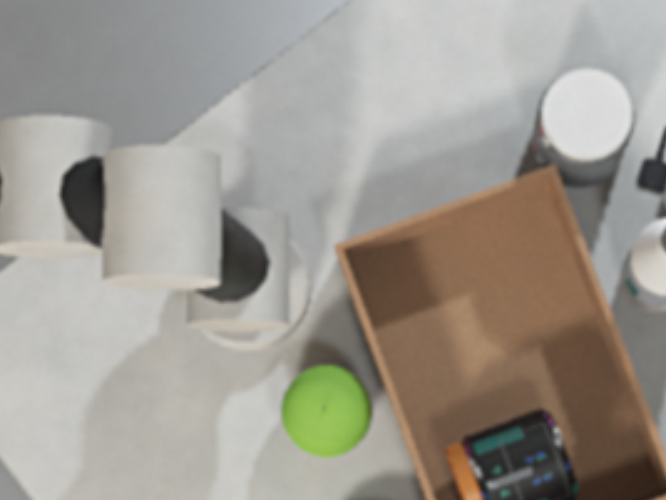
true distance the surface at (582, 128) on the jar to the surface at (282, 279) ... 0.28 meters.
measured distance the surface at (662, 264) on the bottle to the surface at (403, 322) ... 0.27 meters.
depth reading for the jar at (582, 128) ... 1.9 meters.
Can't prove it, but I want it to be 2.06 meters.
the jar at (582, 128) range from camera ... 1.9 meters.
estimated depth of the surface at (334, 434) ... 1.93 meters.
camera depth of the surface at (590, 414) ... 1.98 meters.
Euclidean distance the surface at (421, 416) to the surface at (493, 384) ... 0.07 meters.
